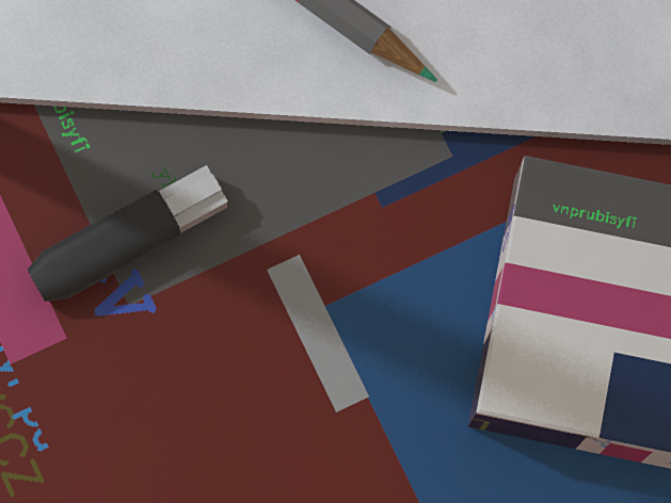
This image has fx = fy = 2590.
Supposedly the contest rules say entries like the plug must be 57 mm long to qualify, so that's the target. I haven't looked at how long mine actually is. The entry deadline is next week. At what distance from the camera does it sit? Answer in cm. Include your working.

Physical size ≈ 5.6 cm
Edge pixels: (35, 285), (218, 185)
Size in pixels = √((218 − 35)² + (285 − 185)²) = 209 px
Distance from the camera = focal length × physical size ÷ size in pixels = 2590 × 5.6 ÷ 209 = 69.4 cm
